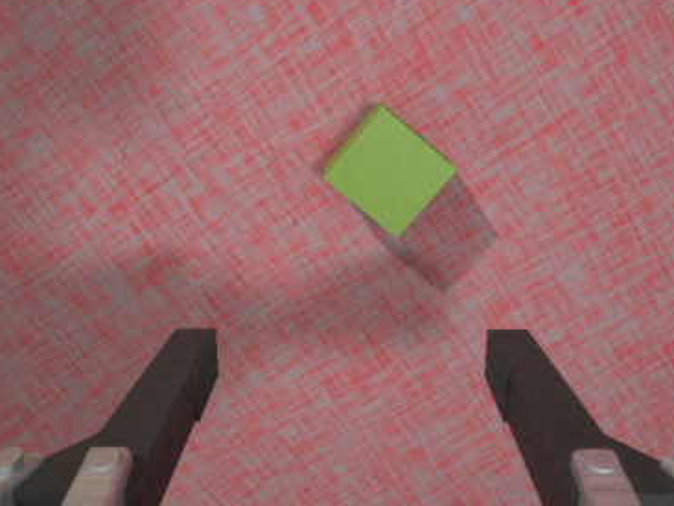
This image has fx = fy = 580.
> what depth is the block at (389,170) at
approximately 19.5 centimetres
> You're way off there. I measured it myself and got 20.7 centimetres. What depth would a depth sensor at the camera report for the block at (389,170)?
20.7 centimetres
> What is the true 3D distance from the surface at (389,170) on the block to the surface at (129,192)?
approximately 10.8 centimetres
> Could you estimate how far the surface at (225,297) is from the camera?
approximately 25.2 centimetres
